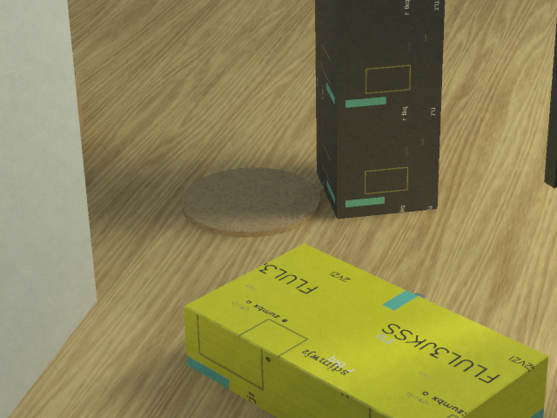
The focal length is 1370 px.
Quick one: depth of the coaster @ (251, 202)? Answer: 898mm
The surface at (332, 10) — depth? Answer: 826mm
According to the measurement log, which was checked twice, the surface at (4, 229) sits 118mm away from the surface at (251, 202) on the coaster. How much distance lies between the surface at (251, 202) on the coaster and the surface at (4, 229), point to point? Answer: 118mm
